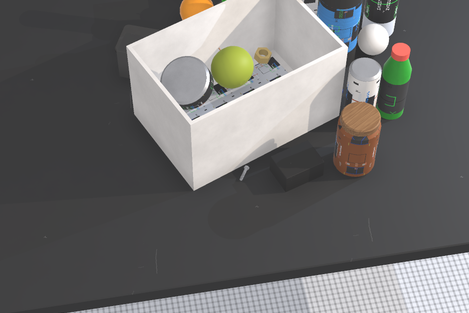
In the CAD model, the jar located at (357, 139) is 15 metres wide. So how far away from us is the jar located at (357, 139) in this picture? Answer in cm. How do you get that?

15 metres can't be right, so I'll go by the picture.
Physical size ≈ 6.8 cm
Opposite edges: (336, 135), (377, 142)
Size in the image = sqrt((377 - 336)^2 + (142 - 135)^2) = 42 px
Focal length ≈ 1010 px
Depth = focal length * physical size / size in the image = 1010 * 6.8 / 42 = 163.5 cm
